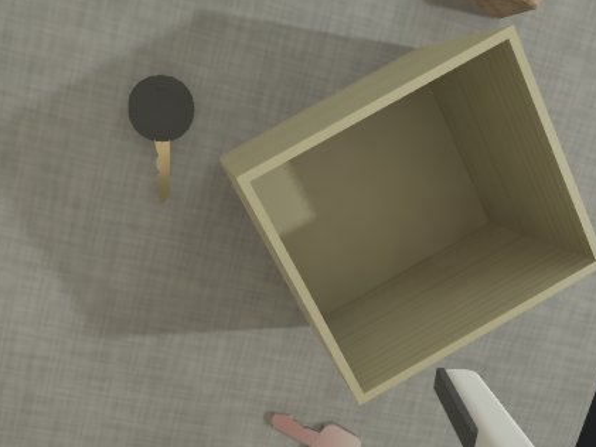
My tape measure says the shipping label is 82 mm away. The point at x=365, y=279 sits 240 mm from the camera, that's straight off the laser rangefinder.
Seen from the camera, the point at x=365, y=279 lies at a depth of 240 mm.
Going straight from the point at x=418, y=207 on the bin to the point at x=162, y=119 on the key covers 118 mm.
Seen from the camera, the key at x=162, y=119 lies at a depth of 203 mm.
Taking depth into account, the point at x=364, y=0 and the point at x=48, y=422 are 226 mm apart.
